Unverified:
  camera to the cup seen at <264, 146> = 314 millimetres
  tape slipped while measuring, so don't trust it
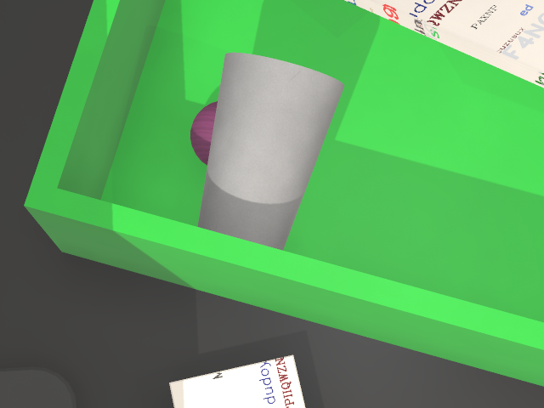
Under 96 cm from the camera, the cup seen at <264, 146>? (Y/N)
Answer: Y
